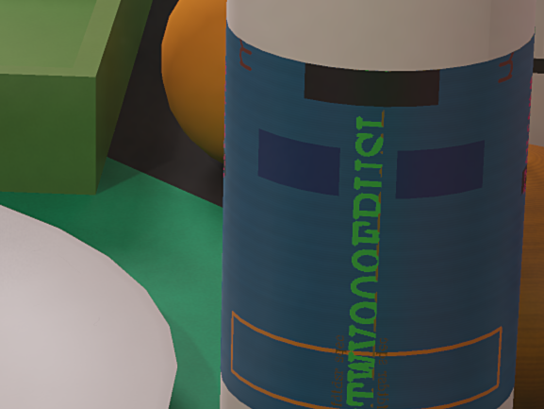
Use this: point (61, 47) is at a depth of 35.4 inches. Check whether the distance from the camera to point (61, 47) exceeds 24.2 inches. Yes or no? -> yes
